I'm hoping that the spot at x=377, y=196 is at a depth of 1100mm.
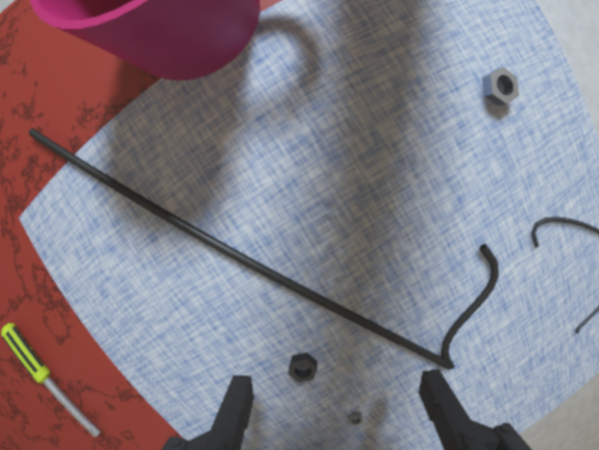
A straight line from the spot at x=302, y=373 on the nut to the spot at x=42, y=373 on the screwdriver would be 210mm long.
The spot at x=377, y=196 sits 175mm from the camera.
